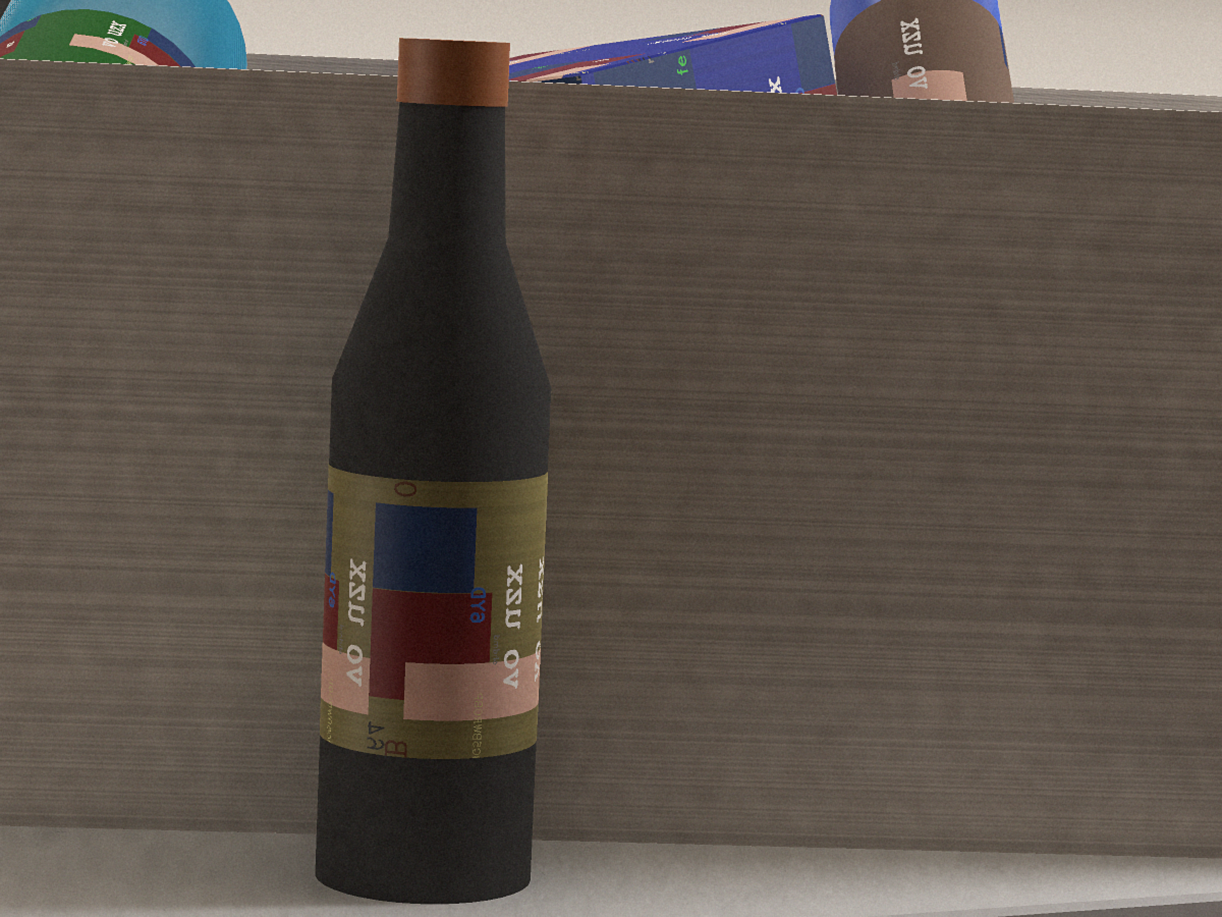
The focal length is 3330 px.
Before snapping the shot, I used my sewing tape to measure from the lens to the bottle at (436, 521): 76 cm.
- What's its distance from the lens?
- 76 cm.
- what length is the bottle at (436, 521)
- 19.9 cm end to end.
